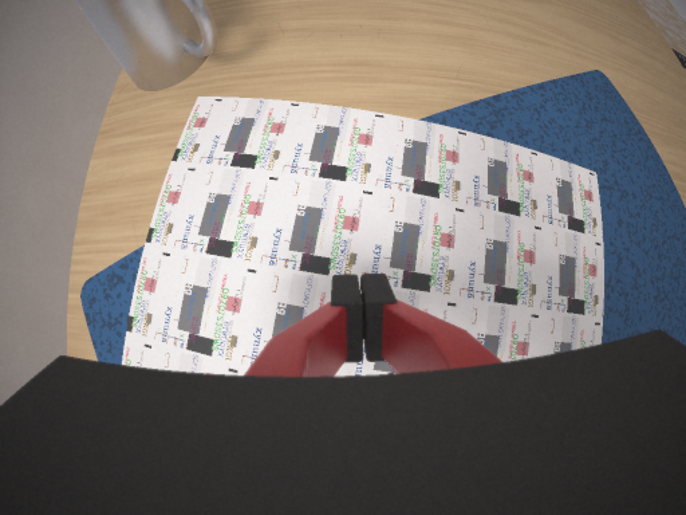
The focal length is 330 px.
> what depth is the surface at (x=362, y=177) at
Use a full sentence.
In camera coordinates, the surface at (x=362, y=177) has a depth of 186mm.
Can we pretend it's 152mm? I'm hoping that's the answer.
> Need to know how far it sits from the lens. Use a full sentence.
The range from the camera to the surface at (x=362, y=177) is 186mm.
